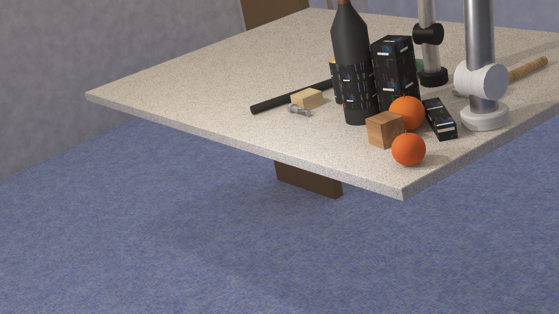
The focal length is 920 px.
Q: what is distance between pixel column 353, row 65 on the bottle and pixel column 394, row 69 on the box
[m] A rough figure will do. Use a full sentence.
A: Measured point to point, pixel column 353, row 65 on the bottle and pixel column 394, row 69 on the box are 0.1 m apart.
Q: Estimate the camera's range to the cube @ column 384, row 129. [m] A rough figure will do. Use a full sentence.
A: The z-distance from the camera to the cube @ column 384, row 129 is 2 m.
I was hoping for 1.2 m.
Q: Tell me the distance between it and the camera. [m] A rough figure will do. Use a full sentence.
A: The cube @ column 384, row 129 is at a depth of 2 m.
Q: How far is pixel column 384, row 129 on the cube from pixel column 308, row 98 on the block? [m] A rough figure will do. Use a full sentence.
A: In the real scene, pixel column 384, row 129 on the cube and pixel column 308, row 98 on the block are separated by 0.4 m, point to point.
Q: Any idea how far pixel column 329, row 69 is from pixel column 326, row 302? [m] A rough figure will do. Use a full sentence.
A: In the real scene, pixel column 329, row 69 and pixel column 326, row 302 are separated by 1 m, point to point.
